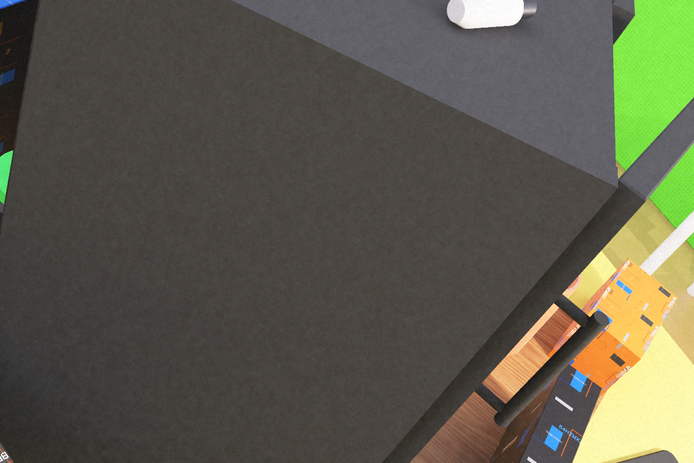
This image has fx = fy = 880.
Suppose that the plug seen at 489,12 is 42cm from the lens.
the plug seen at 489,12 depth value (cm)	42
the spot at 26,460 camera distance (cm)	65.3
